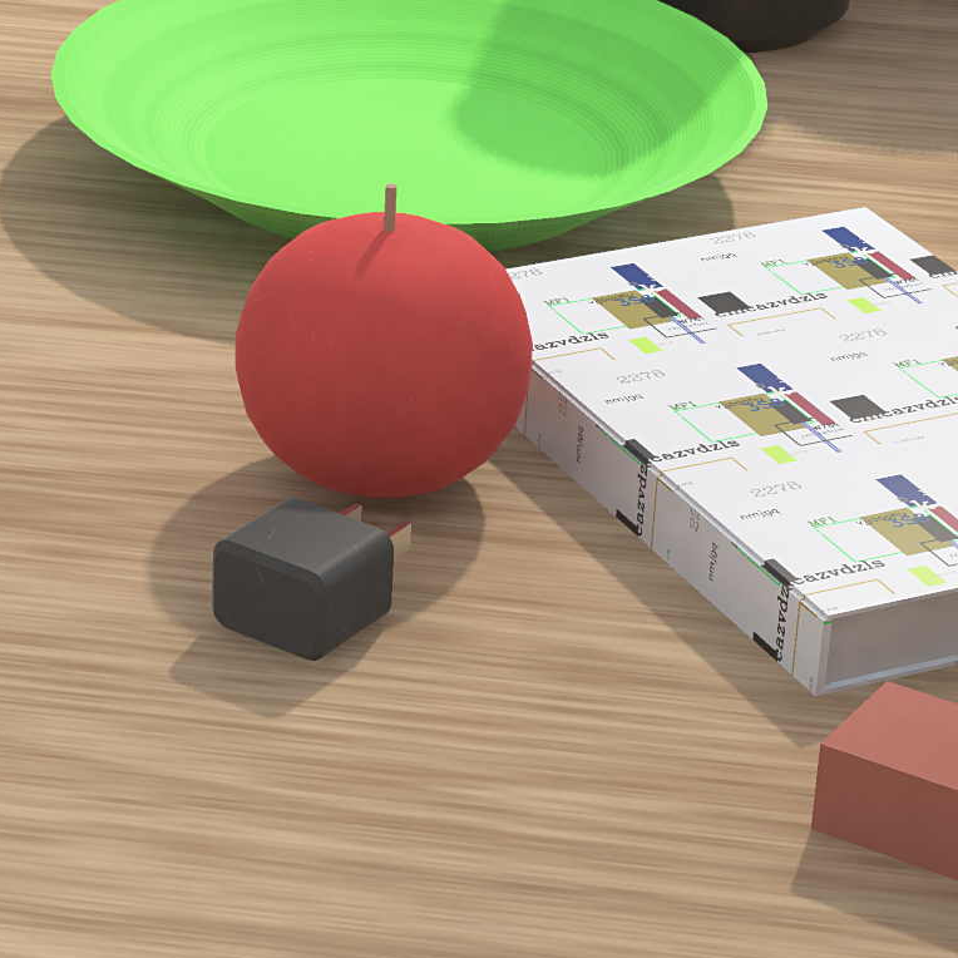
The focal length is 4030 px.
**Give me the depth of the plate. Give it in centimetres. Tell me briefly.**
It's about 107.2 cm away.

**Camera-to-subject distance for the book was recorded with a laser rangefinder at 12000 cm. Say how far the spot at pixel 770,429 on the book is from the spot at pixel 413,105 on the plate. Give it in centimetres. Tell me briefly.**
roughly 22.7 cm

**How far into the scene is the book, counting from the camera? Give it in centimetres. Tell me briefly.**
Roughly 87.6 cm. The 12000 cm figure must have the wrong number or unit.

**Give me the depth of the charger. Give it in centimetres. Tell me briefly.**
About 81.2 cm.

